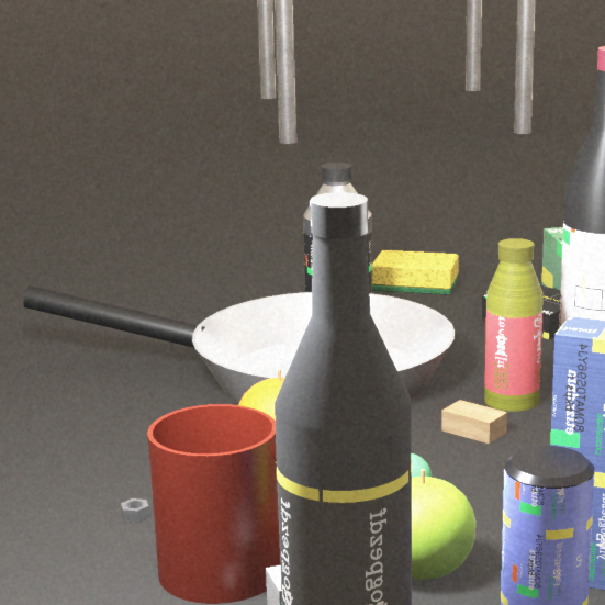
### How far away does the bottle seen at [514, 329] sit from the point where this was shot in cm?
123.5

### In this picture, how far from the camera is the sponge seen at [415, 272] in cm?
156.1

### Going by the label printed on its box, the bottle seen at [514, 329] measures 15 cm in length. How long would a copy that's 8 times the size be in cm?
120

